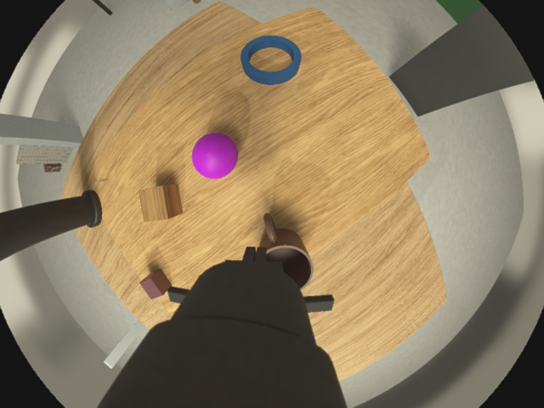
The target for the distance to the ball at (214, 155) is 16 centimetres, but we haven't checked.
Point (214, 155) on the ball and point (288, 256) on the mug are 19 centimetres apart.
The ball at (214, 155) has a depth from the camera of 21 centimetres.
